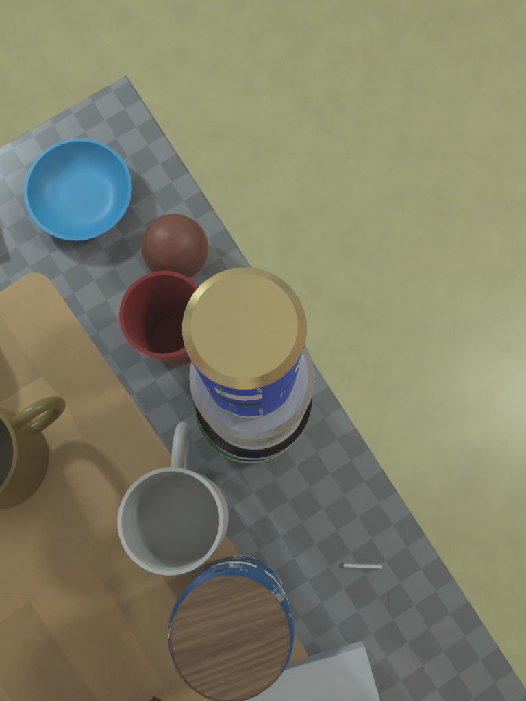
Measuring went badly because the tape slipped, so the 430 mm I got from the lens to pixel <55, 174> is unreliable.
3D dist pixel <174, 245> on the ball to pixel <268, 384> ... 336 mm
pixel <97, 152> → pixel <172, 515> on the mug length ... 323 mm
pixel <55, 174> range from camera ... 710 mm
